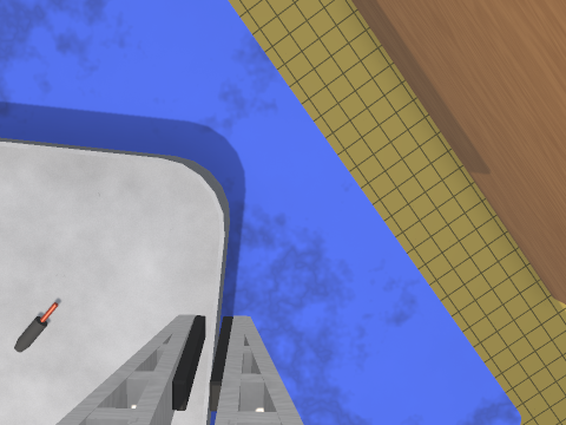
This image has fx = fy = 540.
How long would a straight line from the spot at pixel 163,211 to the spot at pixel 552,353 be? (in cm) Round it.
107 centimetres
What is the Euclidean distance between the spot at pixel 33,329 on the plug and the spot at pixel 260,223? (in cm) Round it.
19 centimetres
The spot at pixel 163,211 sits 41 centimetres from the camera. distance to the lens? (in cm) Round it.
41 centimetres
